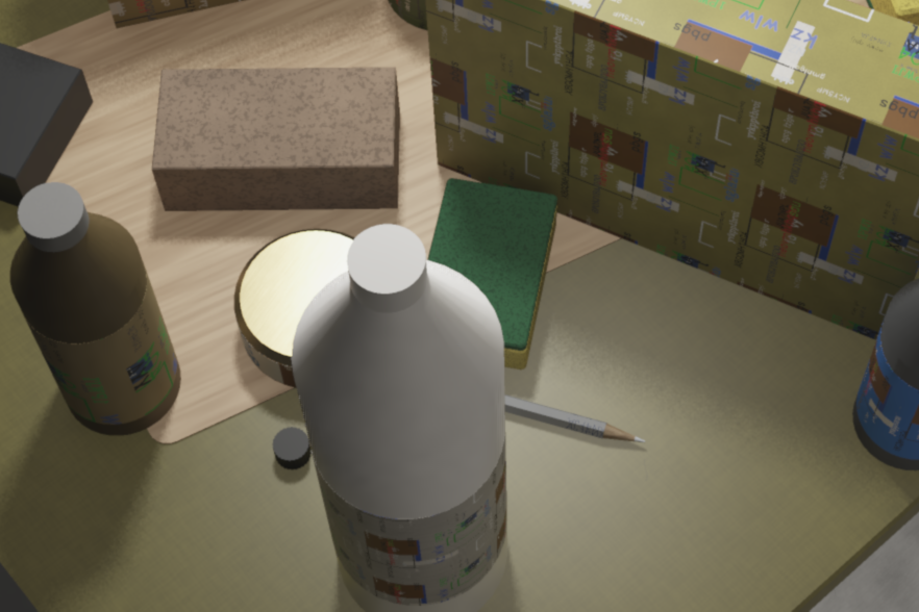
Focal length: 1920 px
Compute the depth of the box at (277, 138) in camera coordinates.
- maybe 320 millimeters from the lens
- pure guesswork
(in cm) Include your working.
Real size ≈ 8.0 cm
Endpoints: (274, 69), (276, 209)
Apparent size = sqrt((276 - 274)^2 + (209 - 69)^2) = 140 px
Distance from the camera = focal length * real size / apparent size = 1920 * 8.0 / 140 = 109.7 cm
